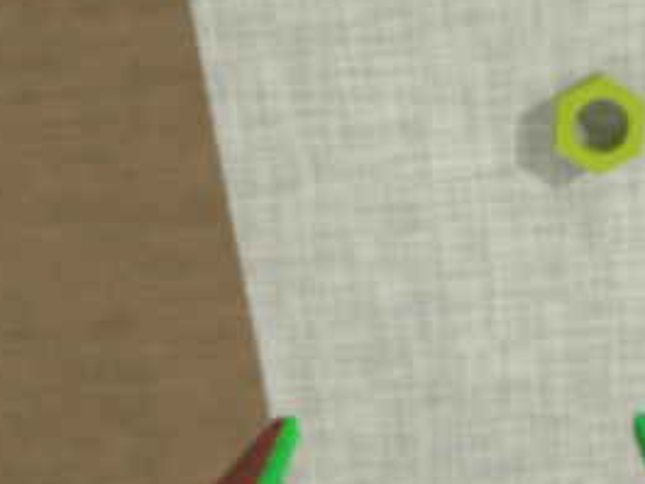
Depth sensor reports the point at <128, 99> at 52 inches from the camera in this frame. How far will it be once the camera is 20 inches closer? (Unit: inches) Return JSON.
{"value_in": 32}
